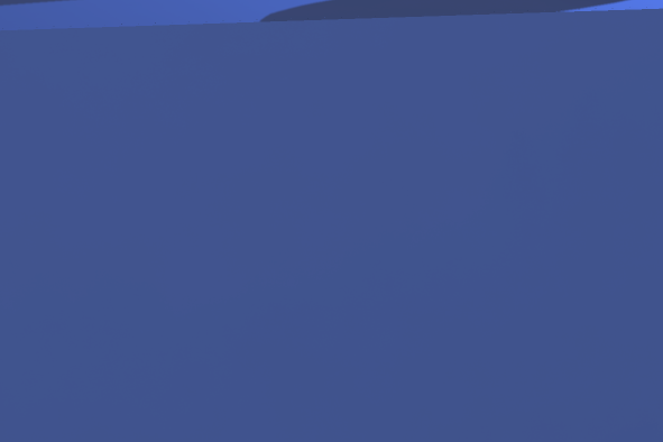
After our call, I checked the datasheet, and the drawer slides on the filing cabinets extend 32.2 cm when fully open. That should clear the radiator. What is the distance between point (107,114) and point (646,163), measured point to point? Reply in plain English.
roughly 23.5 cm
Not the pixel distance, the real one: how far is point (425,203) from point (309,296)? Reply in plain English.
About 6.6 cm.
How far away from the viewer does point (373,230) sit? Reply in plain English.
The depth is 89 cm.
